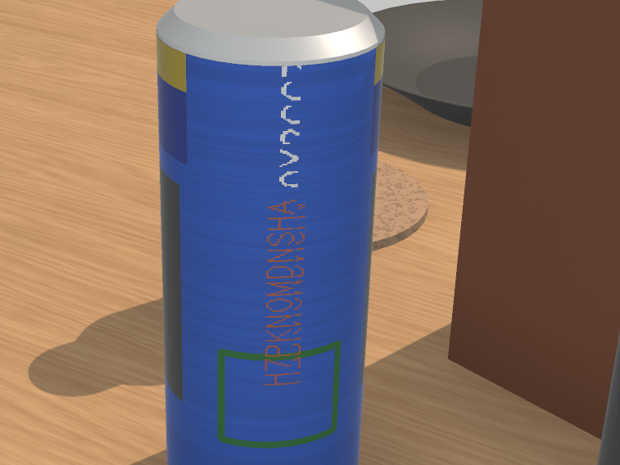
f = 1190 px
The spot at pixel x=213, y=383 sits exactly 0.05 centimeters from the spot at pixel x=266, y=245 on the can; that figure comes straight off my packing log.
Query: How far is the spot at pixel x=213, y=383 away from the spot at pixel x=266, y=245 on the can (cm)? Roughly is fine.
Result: That 0.05 centimeters doesn't fit this picture. I'd estimate 4 centimeters.
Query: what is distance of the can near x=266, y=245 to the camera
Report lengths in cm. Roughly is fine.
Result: 27 centimeters.
